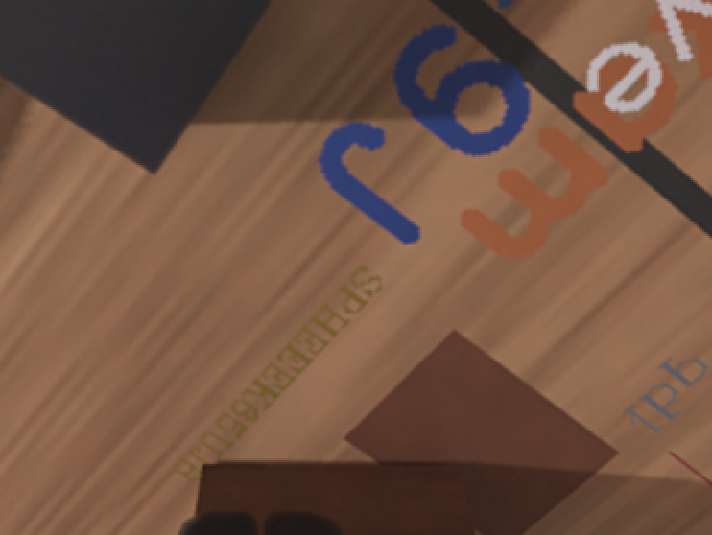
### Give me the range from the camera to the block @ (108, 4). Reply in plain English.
The block @ (108, 4) is at a depth of 10.1 centimeters.

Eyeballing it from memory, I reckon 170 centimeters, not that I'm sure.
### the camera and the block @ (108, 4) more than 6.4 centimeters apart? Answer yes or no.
yes

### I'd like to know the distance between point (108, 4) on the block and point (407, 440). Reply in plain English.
A string stretched from point (108, 4) on the block to point (407, 440) would measure 9.1 centimeters.

